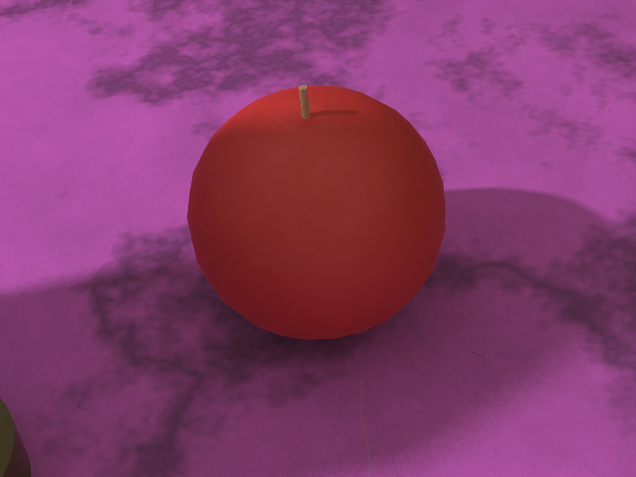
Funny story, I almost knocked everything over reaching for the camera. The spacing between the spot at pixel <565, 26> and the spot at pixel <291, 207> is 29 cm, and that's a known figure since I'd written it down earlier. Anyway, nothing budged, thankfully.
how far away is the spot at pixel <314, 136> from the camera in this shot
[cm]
About 41 cm.
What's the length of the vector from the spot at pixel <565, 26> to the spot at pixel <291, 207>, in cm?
29 cm.
